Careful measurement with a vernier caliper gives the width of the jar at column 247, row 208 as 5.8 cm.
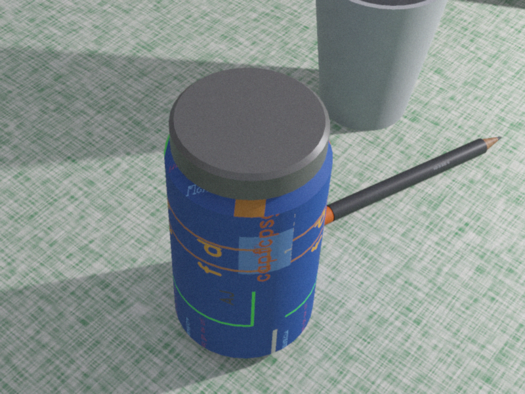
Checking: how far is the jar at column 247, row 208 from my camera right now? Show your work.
Physical size ≈ 5.8 cm (your figure)
Edge pixels: (168, 213), (325, 213)
Size in the image = 325 − 168 = 157 px
Focal length ≈ 870 px
Distance = focal length × physical size ÷ size in the image = 870 × 5.8 ÷ 157 = 32.1 cm
